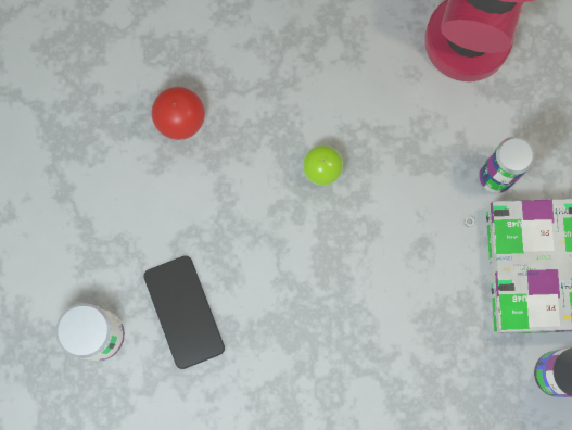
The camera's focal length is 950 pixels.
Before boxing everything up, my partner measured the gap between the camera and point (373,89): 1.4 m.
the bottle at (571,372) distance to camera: 1.18 m
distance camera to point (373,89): 1.4 m
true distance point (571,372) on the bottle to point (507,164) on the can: 0.28 m
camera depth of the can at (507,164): 1.24 m
